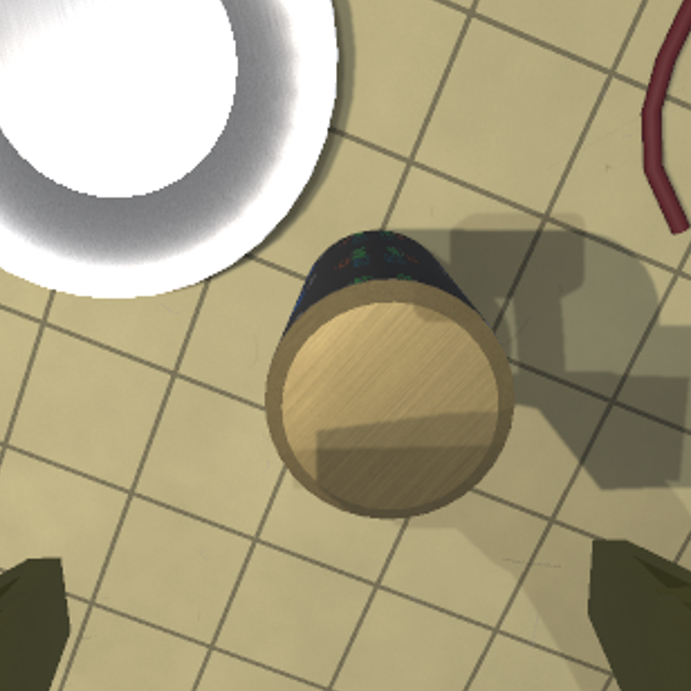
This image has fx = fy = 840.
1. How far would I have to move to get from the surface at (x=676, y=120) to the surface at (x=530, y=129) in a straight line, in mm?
Around 49 mm
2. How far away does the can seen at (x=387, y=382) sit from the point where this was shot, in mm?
Around 173 mm
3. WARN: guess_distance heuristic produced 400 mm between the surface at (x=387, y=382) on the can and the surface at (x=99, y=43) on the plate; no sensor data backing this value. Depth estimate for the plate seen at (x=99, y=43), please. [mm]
Around 283 mm
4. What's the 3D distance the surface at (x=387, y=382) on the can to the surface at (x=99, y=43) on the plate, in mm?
Around 180 mm
